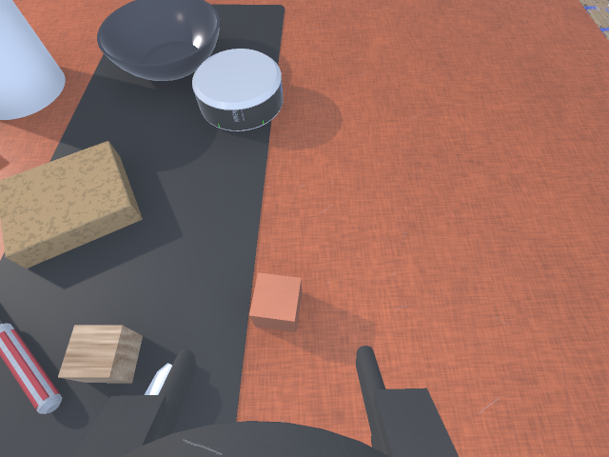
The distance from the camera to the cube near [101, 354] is 21.6 centimetres.
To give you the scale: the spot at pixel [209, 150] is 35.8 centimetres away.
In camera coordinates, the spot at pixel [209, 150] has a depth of 35.8 centimetres.
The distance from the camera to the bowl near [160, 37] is 43.6 centimetres.
